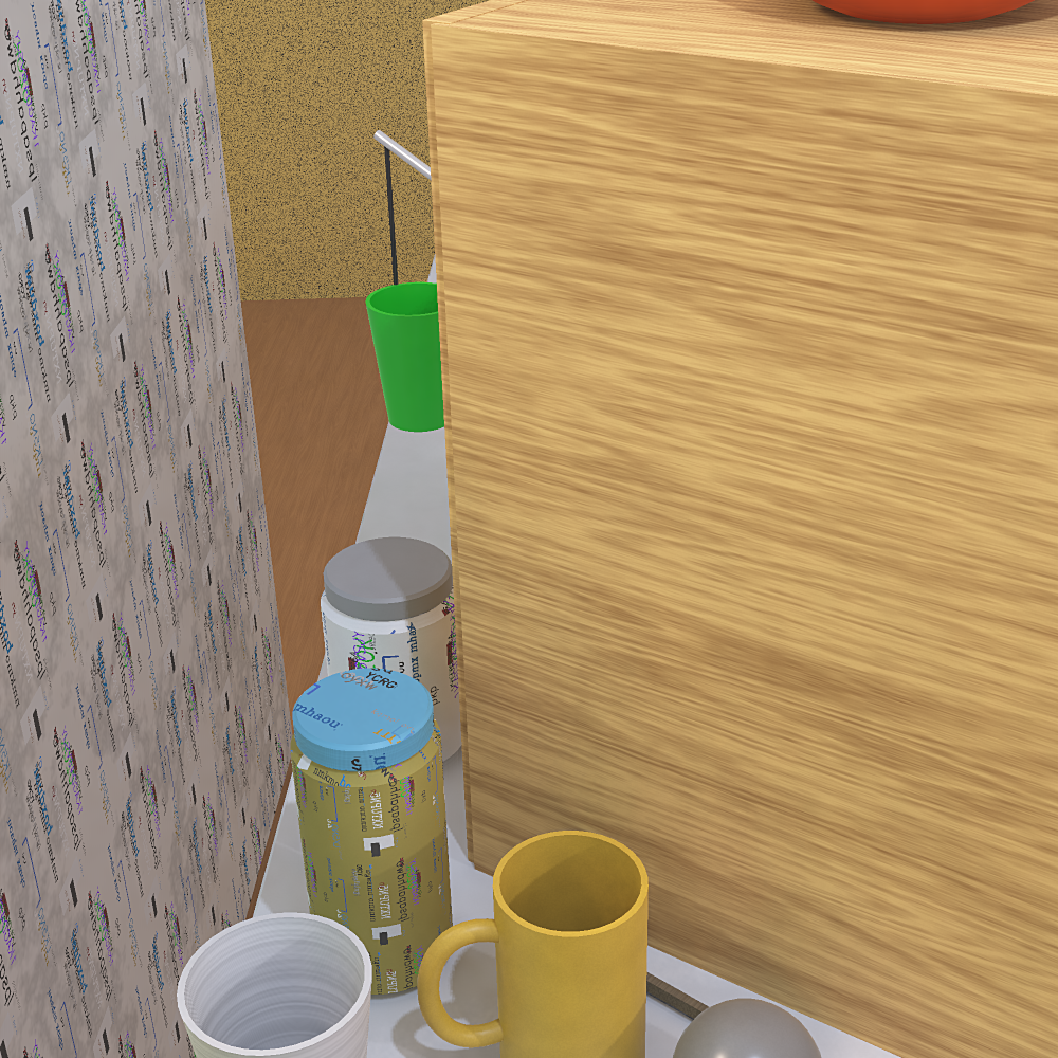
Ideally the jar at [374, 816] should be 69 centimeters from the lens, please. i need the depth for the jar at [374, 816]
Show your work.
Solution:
True size ≈ 6.8 cm
Endpoints: (300, 839), (445, 822)
Size in pixels = √((445 − 300)² + (839 − 822)²) = 146 px
Focal length ≈ 1550 px
Distance = focal length × true size / size in pixels = 1550 × 6.8 / 146 = 72.2 cm
